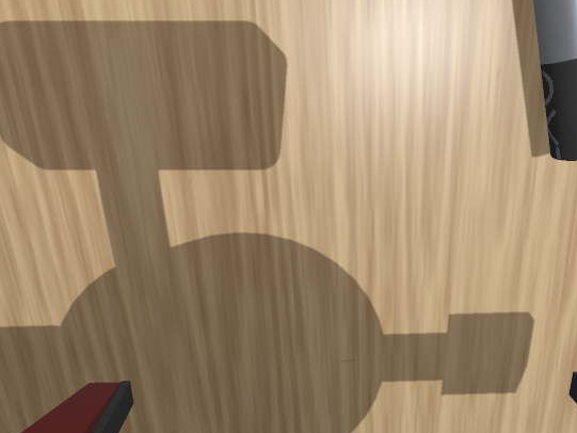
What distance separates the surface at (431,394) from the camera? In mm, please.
138 mm.
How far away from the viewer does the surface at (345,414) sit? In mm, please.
140 mm.
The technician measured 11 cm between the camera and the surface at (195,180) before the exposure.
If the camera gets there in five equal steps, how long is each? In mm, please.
22 mm.
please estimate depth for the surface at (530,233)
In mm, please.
114 mm.
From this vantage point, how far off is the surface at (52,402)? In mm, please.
130 mm.
